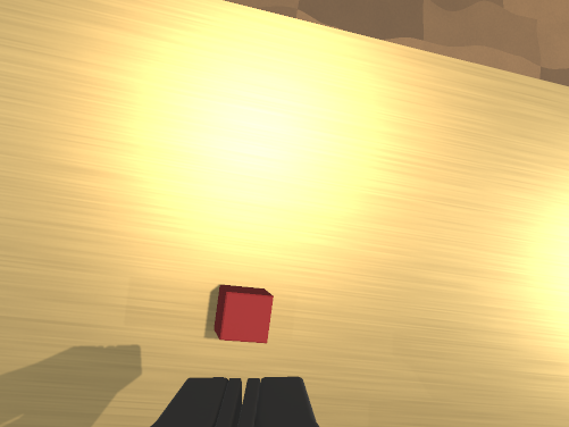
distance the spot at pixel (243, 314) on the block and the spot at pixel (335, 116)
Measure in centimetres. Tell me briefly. 8.4 centimetres or so.
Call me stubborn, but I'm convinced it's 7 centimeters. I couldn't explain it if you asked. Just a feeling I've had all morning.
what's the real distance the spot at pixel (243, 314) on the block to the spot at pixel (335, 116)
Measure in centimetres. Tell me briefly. I'd say 8.4 centimetres.
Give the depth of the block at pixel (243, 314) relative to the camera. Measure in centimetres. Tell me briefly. I'd estimate 21.2 centimetres.
